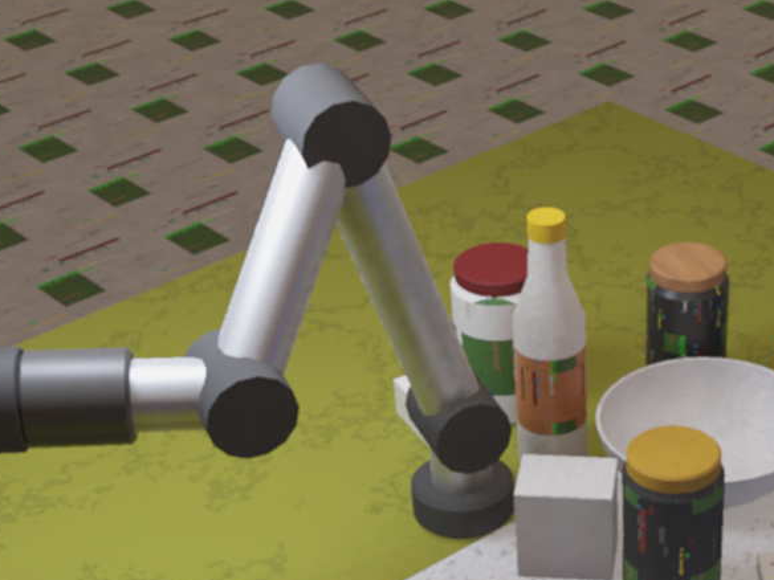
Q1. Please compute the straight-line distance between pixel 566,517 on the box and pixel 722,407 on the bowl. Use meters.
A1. Roughly 0.25 m.

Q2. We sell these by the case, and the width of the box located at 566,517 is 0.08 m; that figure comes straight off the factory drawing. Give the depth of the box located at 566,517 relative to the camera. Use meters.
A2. Roughly 1.44 m.

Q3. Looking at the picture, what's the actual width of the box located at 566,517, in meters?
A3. 0.08 m.

